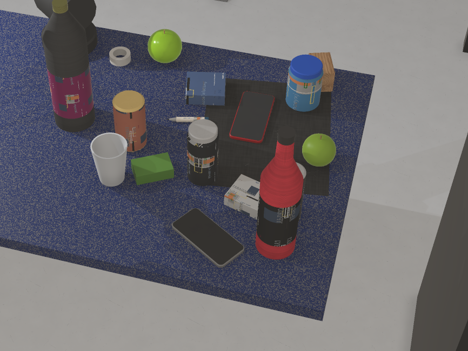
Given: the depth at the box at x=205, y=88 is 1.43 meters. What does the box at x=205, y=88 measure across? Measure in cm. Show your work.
Distance from the camera ≈ 143.0 cm (from the question)
Endpoints: (186, 87), (225, 89)
Span in pixels = √((225 − 186)² + (89 − 87)²) = 39 px
Focal length ≈ 900 px
True span = distance from the camera × span in pixels ÷ focal length = 143.0 × 39 ÷ 900 = 6.2 cm
